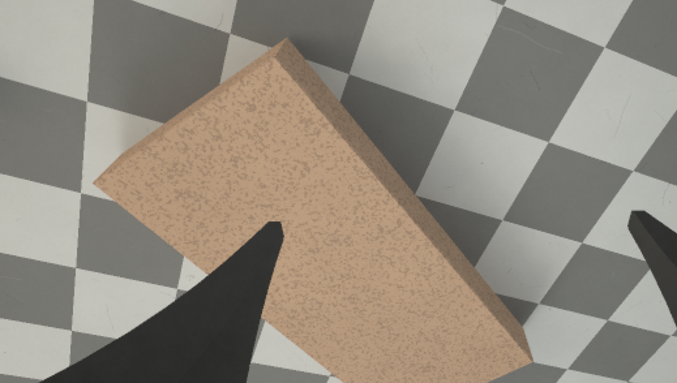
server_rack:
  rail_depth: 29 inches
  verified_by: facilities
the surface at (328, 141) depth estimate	9 inches.
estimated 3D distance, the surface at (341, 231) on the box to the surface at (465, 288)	3 inches.
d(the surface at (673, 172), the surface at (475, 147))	5 inches.
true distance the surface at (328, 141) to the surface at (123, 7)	4 inches.
